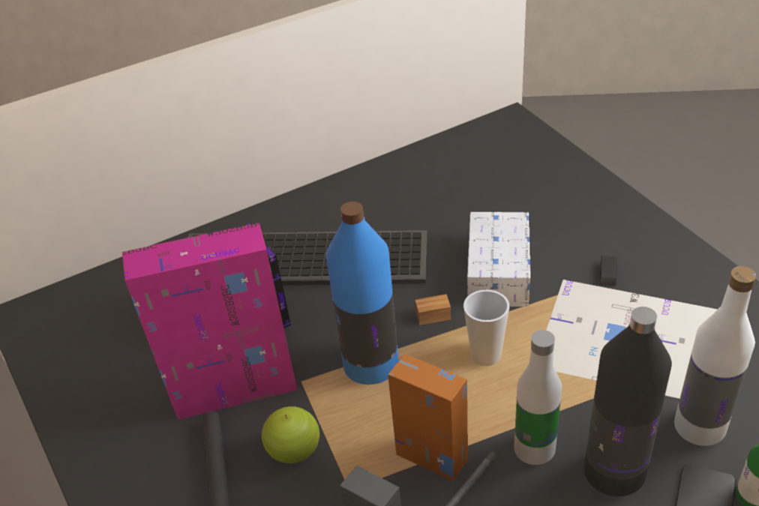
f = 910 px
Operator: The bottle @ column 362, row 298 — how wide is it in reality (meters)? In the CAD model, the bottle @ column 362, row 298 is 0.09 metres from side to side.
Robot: 0.09 metres.
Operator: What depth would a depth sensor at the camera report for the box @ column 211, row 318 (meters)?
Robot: 1.32 metres.
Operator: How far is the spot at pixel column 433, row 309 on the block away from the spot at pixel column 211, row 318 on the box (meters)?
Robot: 0.4 metres.
